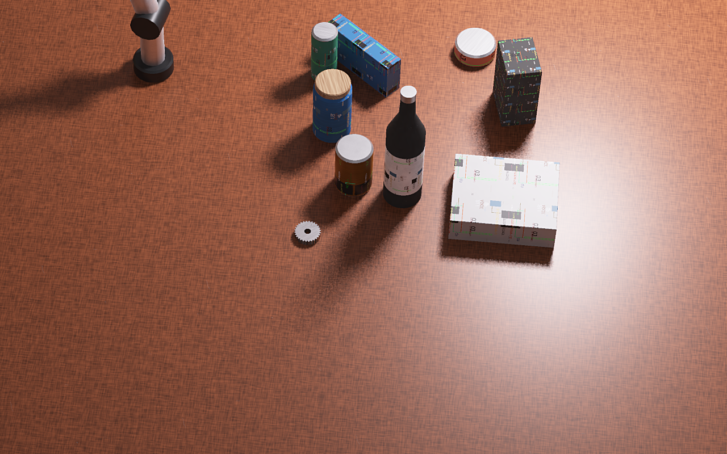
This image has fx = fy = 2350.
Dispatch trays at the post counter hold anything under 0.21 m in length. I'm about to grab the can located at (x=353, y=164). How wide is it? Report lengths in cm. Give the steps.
Distance ≈ 454.3 cm
Opposite edges: (335, 164), (372, 165)
Size in pixels = √((372 - 335)² + (165 - 164)²) = 37 px
Physical size = distance · size in pixels / focal length = 454.3 · 37 / 2350 = 7.2 cm
